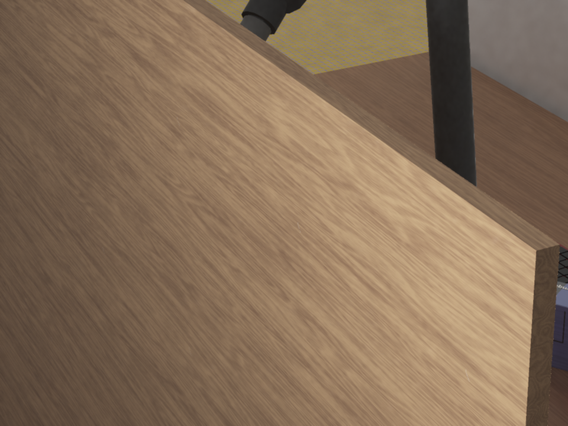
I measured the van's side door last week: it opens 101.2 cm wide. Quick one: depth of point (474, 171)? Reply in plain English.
It's roughly 202.7 cm from the lens.
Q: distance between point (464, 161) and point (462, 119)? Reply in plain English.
It's about 5.9 cm.
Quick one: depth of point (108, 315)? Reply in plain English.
Maybe 209.3 cm.
